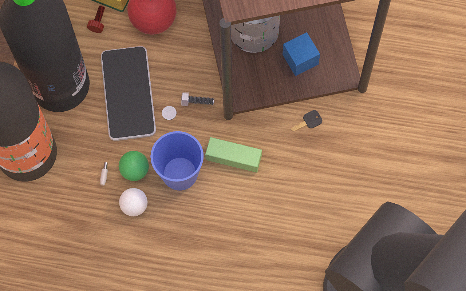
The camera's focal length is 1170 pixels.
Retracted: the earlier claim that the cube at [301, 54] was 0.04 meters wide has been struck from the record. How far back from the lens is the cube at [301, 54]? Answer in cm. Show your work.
Physical span ≈ 4.8 cm
Opposite edges: (286, 61), (315, 47)
Span in pixels = √((315 − 286)² + (61 − 47)²) = 32 px
Distance from the camera = focal length × physical span / span in pixels = 1170 × 4.8 / 32 = 175.5 cm
